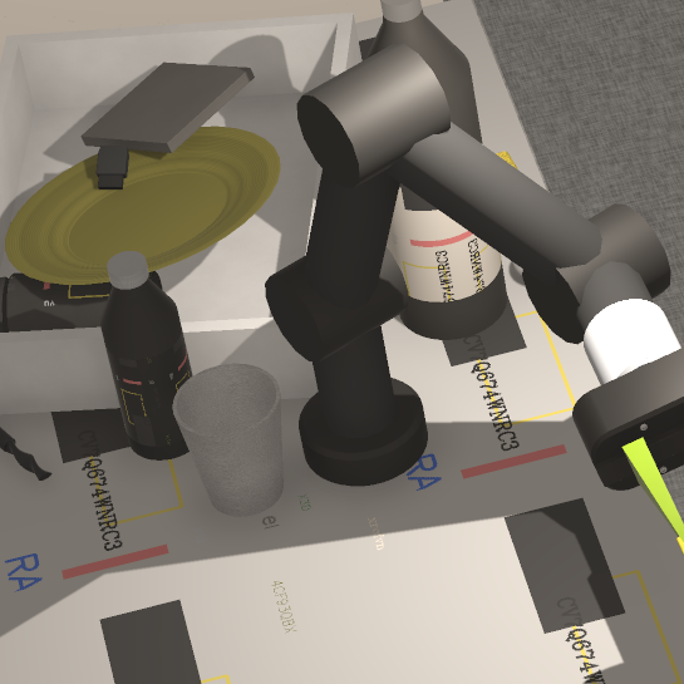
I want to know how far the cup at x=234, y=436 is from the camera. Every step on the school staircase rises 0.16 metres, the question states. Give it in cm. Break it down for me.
Real size: about 7.3 cm
Edges: (192, 458), (280, 421)
Size in pixels = sqrt((280 - 192)^2 + (458 - 421)^2) = 95 px
Focal length: about 4360 px
Distance = focal length * real size / size in pixels = 4360 * 7.3 / 95 = 335.0 cm
